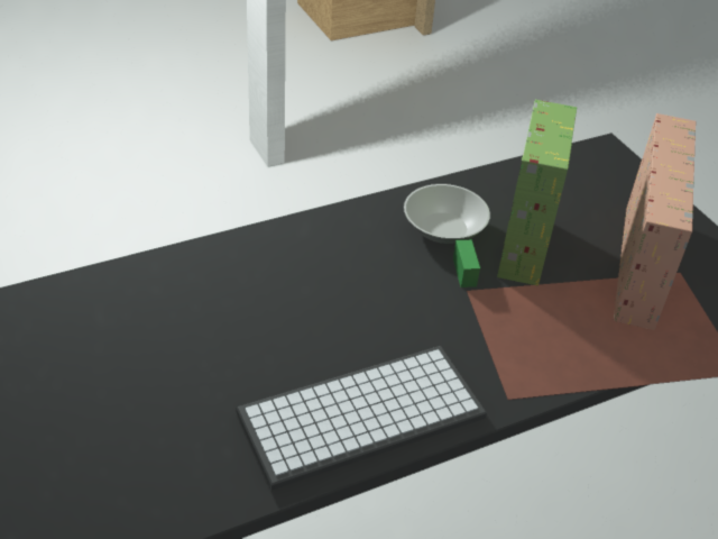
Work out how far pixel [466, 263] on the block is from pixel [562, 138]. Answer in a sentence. In the real scene, pixel [466, 263] on the block and pixel [562, 138] are separated by 23 cm, point to point.
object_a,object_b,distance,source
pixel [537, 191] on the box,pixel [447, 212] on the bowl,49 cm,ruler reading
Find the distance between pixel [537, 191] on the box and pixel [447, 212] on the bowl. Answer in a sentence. Between pixel [537, 191] on the box and pixel [447, 212] on the bowl, the distance is 49 cm.
